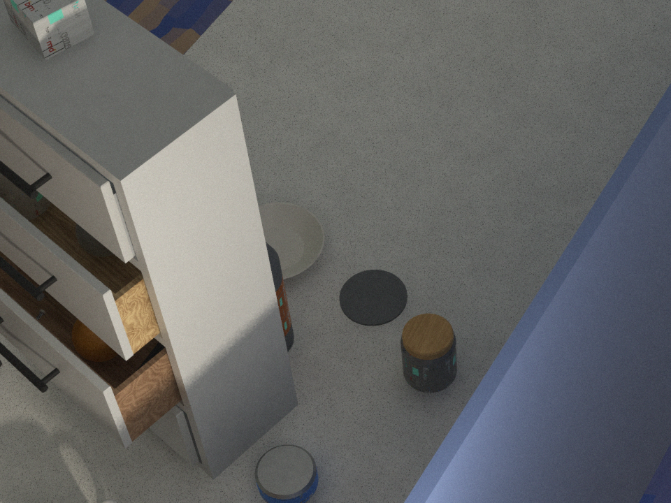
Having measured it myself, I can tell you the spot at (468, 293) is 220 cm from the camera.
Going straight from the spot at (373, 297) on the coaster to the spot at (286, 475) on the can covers 35 cm.
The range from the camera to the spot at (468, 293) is 220 cm.
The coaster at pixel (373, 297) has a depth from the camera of 221 cm.
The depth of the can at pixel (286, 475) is 199 cm.
